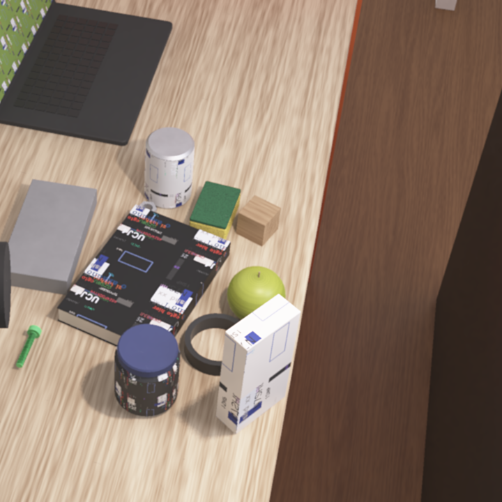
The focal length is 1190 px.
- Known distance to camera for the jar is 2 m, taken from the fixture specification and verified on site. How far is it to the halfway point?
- It works out to 1 m.
